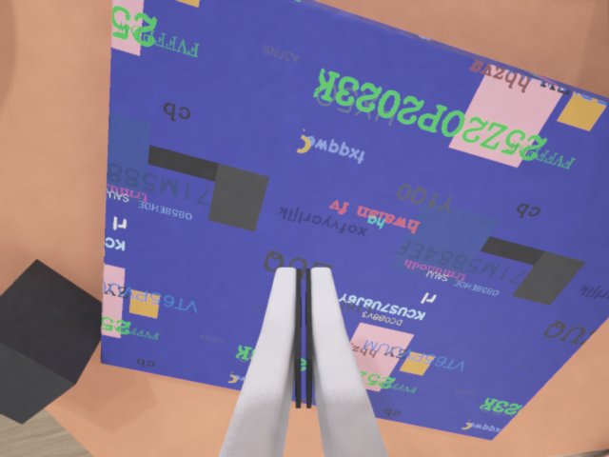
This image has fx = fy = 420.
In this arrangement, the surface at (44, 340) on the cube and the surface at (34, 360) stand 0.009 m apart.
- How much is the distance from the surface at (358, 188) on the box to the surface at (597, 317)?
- 0.114 m
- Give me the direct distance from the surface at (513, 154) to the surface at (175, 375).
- 0.166 m
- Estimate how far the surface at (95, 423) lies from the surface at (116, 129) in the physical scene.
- 0.2 m
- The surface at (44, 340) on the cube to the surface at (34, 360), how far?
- 0.009 m
